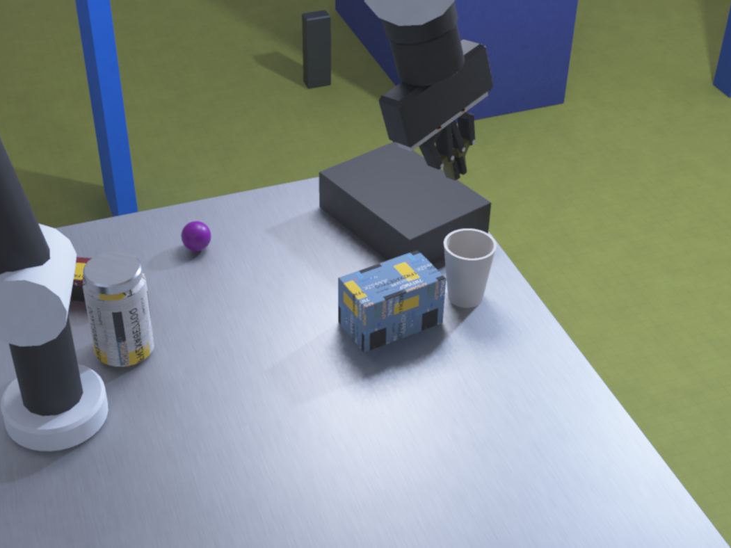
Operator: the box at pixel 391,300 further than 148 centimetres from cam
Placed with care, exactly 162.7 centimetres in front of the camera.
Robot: Yes
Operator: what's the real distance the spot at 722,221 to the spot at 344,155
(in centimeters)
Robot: About 123.9 centimetres
